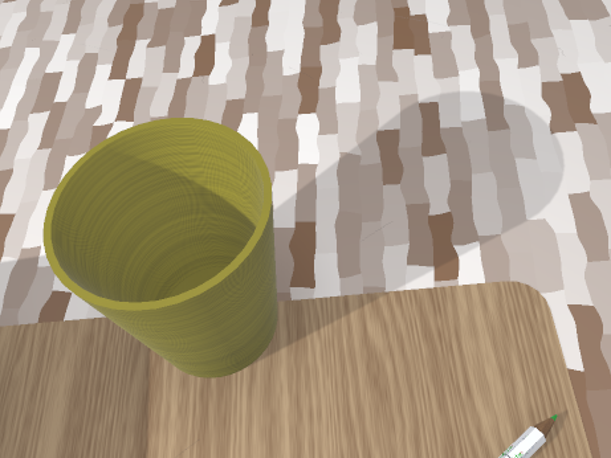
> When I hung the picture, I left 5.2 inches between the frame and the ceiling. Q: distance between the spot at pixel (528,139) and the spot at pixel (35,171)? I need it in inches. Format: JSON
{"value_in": 11.3}
